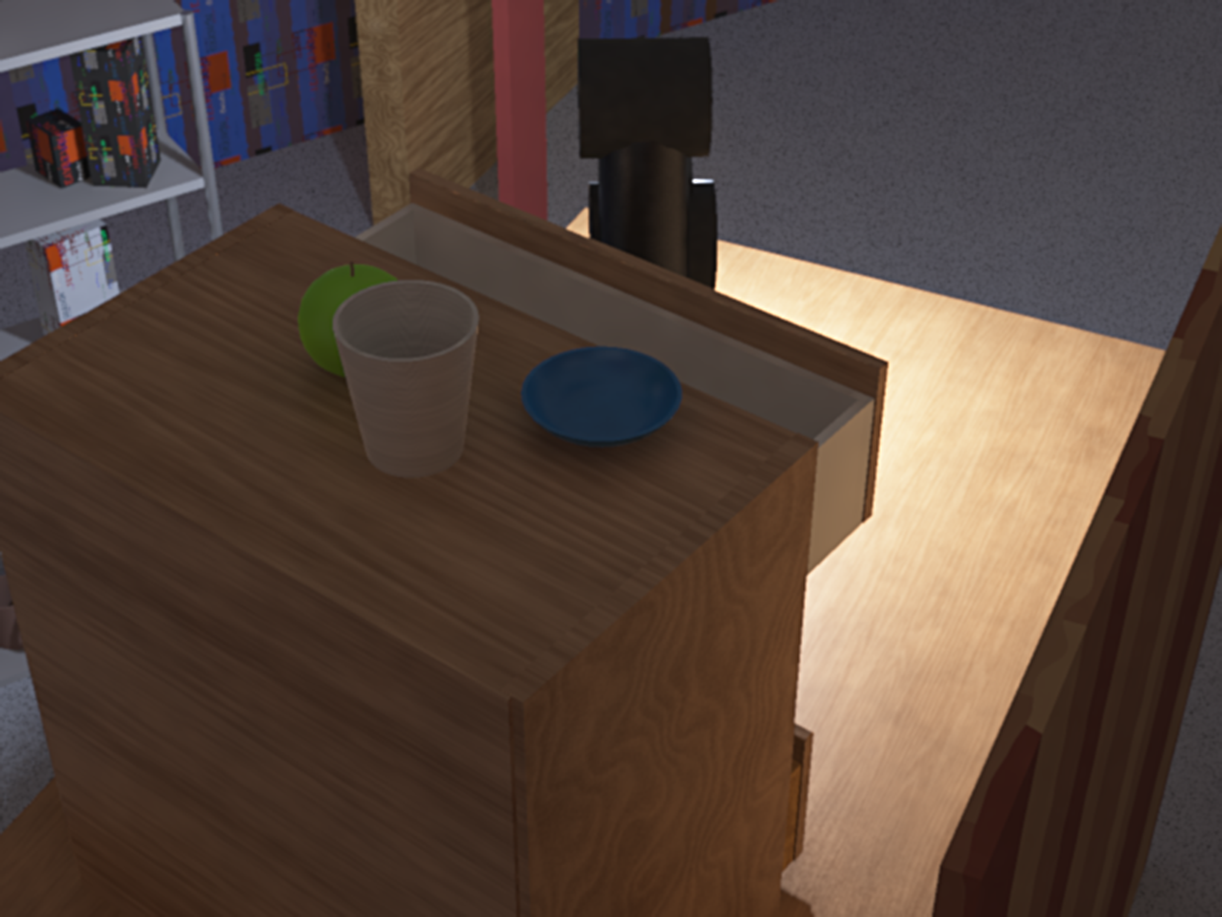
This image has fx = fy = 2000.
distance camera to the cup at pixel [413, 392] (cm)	118.3
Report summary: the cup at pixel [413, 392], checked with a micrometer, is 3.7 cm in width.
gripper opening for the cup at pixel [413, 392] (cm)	3.7
